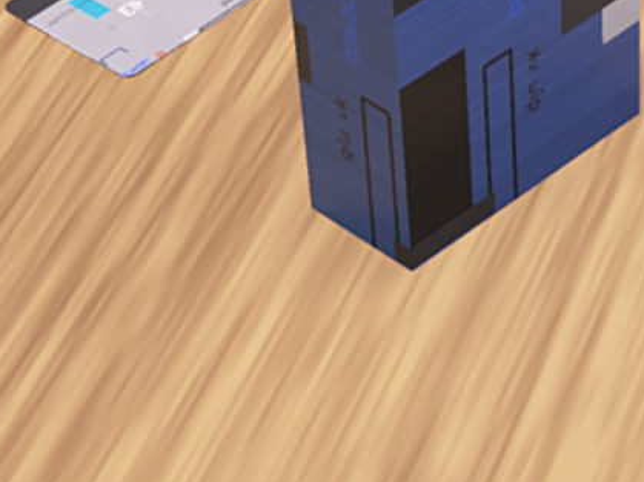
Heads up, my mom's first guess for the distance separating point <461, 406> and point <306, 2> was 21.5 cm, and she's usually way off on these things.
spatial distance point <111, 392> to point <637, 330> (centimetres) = 13.1
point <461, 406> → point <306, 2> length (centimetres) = 10.7
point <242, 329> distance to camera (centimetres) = 72.2
